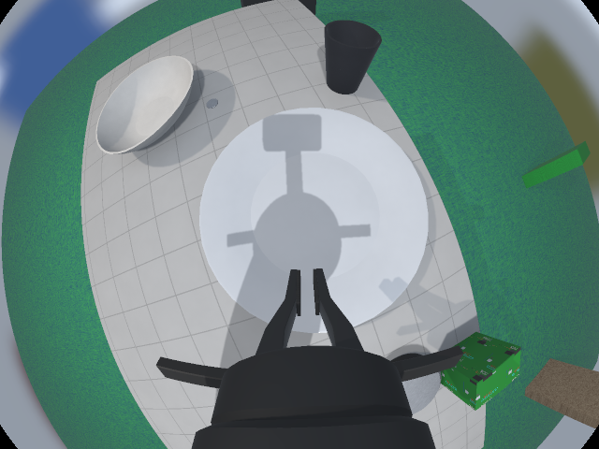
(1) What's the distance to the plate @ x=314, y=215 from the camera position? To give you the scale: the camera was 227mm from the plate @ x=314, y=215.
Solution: 227mm
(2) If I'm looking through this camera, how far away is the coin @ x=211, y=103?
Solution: 255mm
